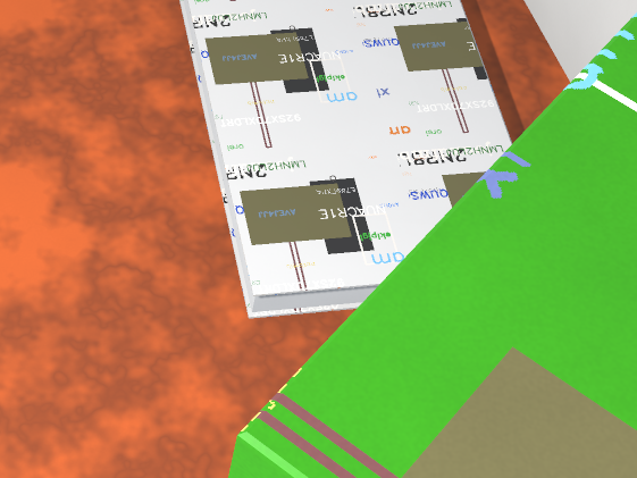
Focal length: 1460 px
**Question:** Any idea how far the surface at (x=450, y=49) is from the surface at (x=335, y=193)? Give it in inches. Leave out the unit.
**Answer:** 3.8

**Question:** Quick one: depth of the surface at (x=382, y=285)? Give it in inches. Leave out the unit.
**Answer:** 8

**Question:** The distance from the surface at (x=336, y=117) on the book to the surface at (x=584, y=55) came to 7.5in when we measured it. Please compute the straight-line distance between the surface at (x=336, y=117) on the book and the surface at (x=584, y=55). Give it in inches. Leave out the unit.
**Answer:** 7.5

